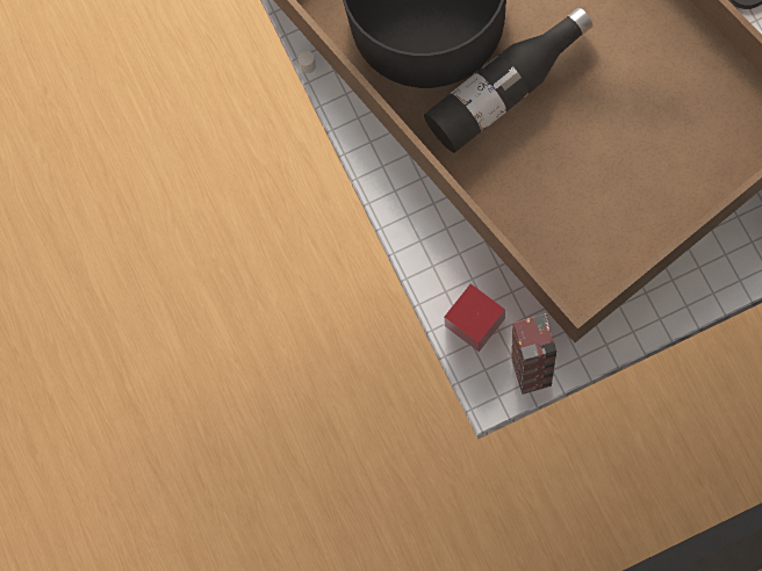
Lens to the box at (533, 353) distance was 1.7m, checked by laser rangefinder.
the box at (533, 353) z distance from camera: 1.7m
